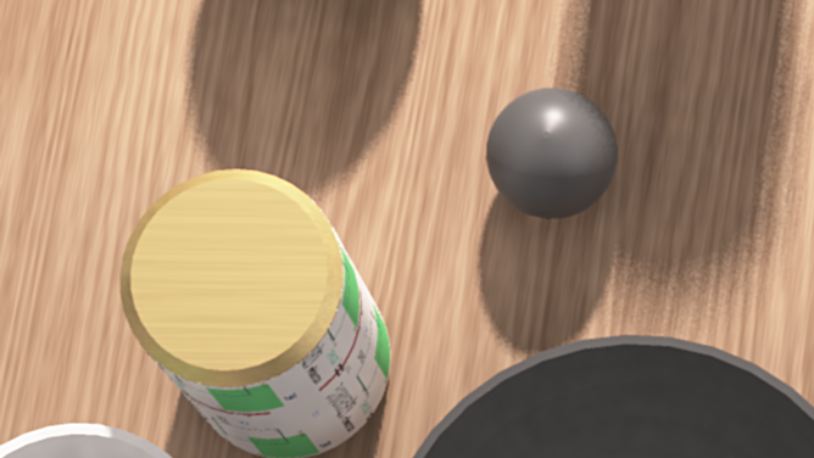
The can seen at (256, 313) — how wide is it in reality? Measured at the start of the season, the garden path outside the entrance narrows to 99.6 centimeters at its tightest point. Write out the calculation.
Distance ≈ 104.5 cm
Opposite edges: (167, 375), (347, 255)
Size in the image = √((347 − 167)² + (375 − 255)²) = 216 px
Focal length ≈ 3560 px
True size = distance × size in the image / focal length = 104.5 × 216 / 3560 = 6.3 cm
